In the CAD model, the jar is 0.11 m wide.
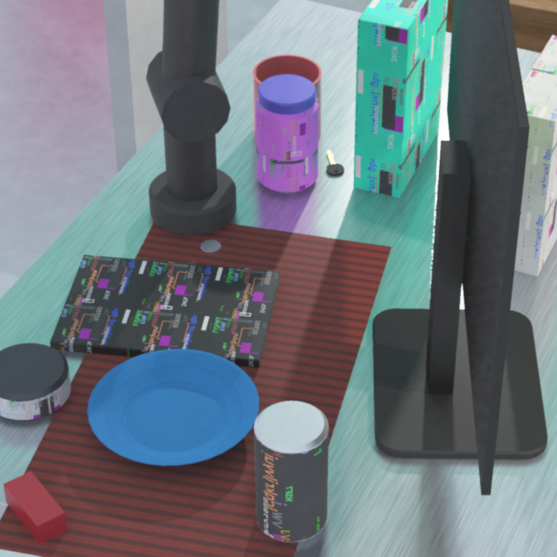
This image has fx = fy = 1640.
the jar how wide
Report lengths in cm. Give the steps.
Physical span = 11.0 cm (given)
Answer: 11.0 cm
